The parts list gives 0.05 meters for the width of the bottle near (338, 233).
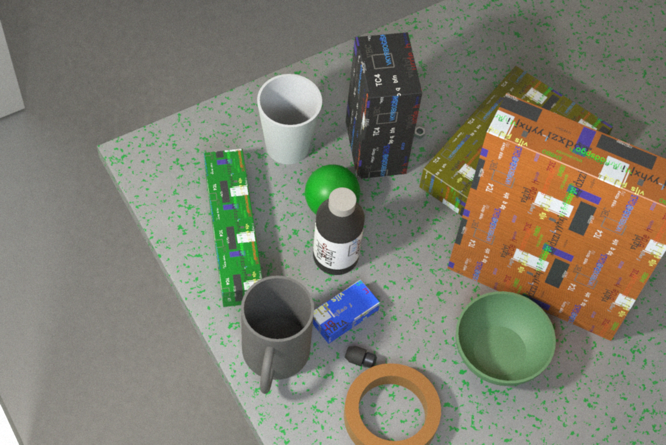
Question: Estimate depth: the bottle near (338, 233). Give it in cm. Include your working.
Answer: Physical size = 5.0 cm (your figure)
Opposite edges: (315, 228), (362, 234)
Size in the image = √((362 - 315)² + (234 - 228)²) = 47 px
Focal length ≈ 1230 px
Depth = focal length × physical size / size in the image = 1230 × 5.0 / 47 = 130.9 cm
